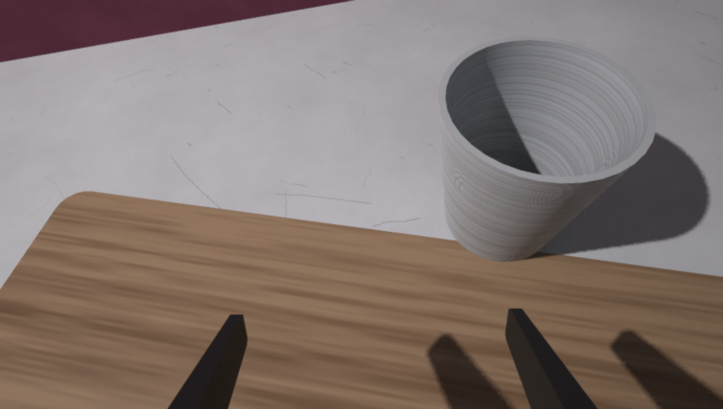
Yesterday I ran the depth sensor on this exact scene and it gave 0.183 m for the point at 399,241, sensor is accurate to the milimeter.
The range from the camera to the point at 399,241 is 0.183 m.
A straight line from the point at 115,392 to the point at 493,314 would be 0.141 m long.
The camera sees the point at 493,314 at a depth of 0.164 m.
